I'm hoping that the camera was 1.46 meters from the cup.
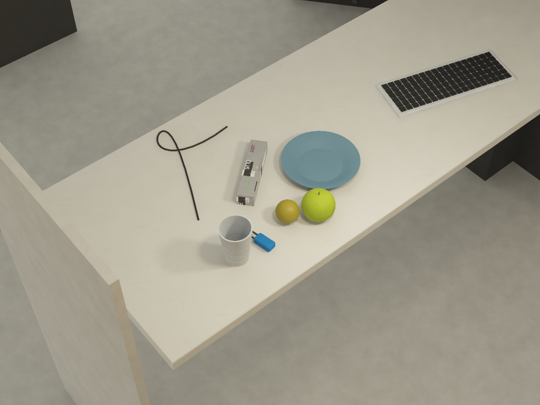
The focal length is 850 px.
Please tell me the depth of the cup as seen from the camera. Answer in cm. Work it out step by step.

Actual size ≈ 11.9 cm
Edges: (235, 214), (235, 266)
Apparent size = 266 − 214 = 52 px
Distance = focal length × actual size ÷ apparent size = 850 × 11.9 ÷ 52 = 194.5 cm
